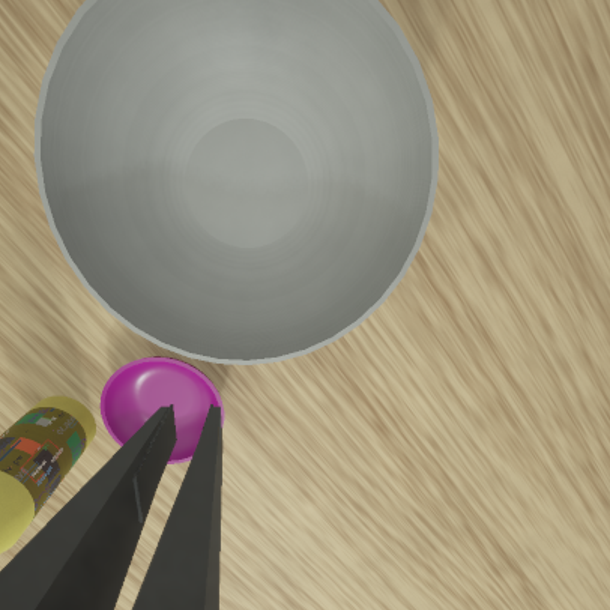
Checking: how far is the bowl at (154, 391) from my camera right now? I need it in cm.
26.2 cm
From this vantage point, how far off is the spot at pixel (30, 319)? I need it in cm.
24.1 cm
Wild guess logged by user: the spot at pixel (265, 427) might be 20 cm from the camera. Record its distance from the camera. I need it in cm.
28.3 cm
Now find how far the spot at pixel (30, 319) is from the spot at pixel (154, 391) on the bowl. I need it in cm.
10.4 cm
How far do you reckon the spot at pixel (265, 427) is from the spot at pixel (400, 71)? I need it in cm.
25.2 cm
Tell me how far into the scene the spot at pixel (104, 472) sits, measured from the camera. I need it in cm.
8.3 cm
